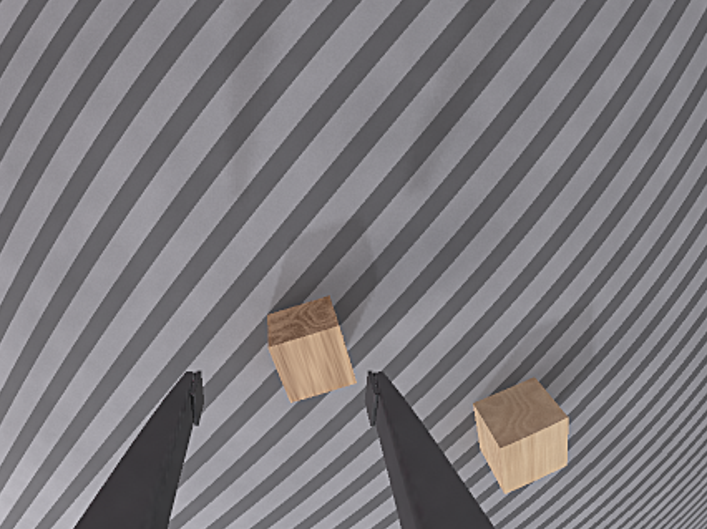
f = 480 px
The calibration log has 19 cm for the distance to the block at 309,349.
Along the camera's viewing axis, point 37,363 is 20.3 cm out.
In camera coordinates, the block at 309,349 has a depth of 19 cm.
